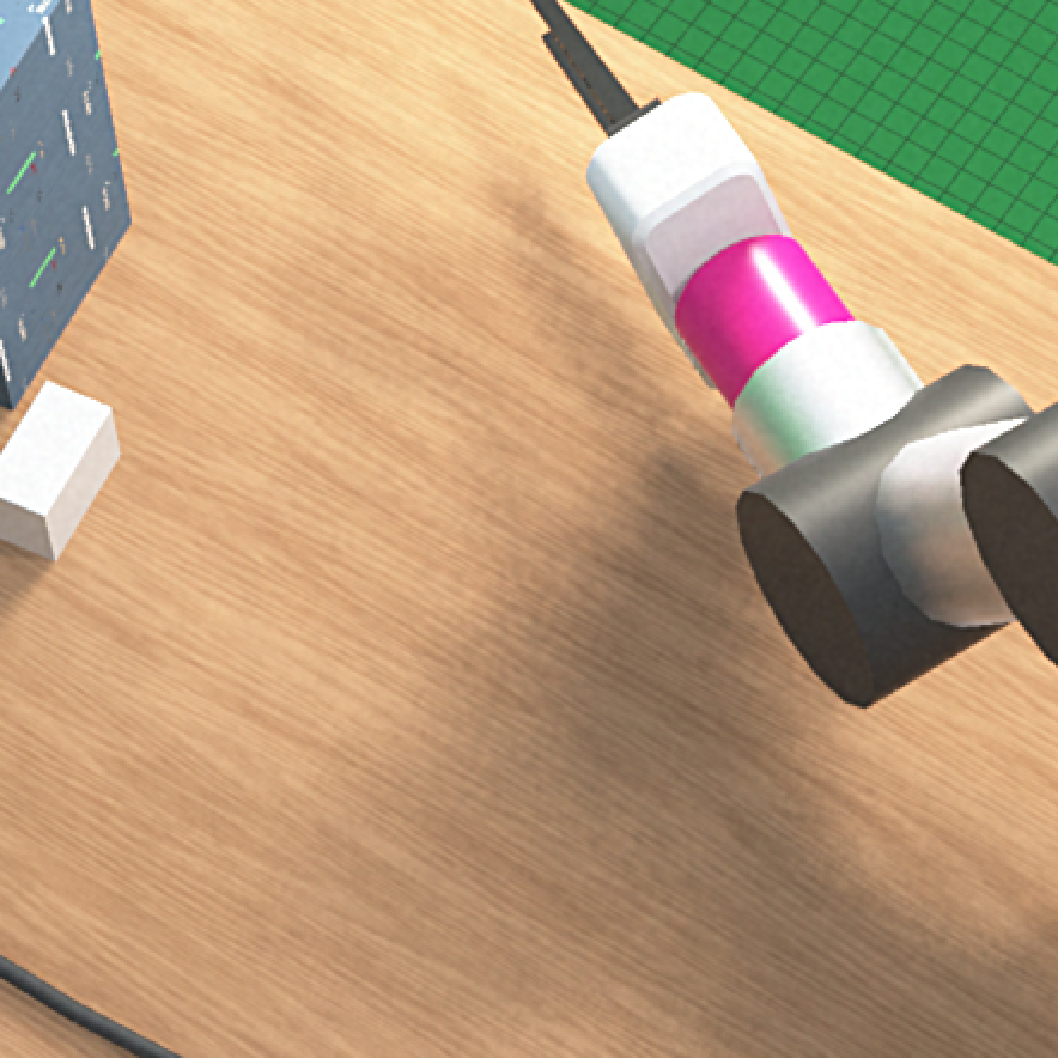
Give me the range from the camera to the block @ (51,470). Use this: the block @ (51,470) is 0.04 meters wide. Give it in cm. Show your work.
Actual size ≈ 4.0 cm (given)
Opposite edges: (9, 445), (92, 496)
Apparent size = √((92 − 9)² + (496 − 445)²) = 97 px
Focal length ≈ 4530 px
Distance = focal length × actual size ÷ apparent size = 4530 × 4.0 ÷ 97 = 186.8 cm
